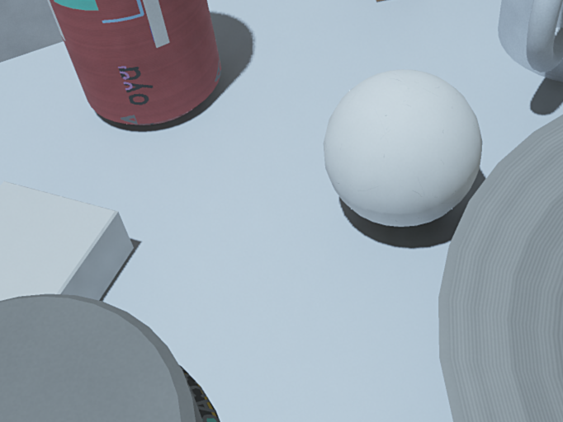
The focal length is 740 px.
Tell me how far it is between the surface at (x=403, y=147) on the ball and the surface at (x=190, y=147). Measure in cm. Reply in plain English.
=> Estimated: 11.5 centimetres.
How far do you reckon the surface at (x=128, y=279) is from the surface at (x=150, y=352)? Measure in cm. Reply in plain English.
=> Estimated: 16.2 centimetres.
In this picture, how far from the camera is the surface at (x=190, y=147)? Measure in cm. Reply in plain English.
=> I'd say 32.7 centimetres.
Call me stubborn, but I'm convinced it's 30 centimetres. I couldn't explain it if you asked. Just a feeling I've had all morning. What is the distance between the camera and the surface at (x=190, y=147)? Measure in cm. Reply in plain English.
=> It's roughly 32.7 centimetres from the lens.
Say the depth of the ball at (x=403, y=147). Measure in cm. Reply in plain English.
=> That's 24.4 centimetres.
